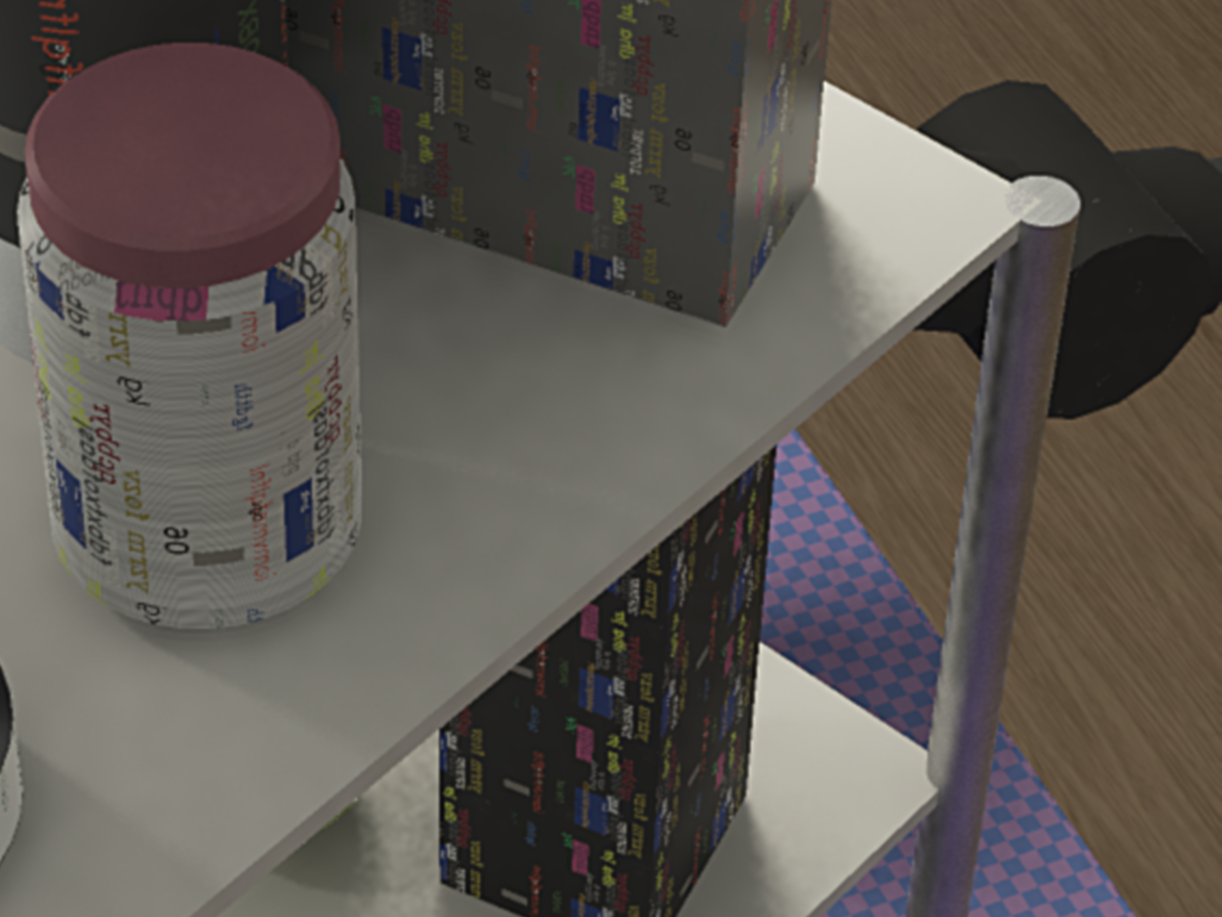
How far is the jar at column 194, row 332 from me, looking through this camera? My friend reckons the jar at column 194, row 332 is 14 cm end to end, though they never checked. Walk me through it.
True size ≈ 13.8 cm
Endpoints: (179, 43), (202, 626)
Size in the image = √((202 - 179)² + (626 - 43)²) = 583 px
Focal length ≈ 3700 px
Distance = focal length × true size / size in the image = 3700 × 13.8 / 583 = 87.6 cm
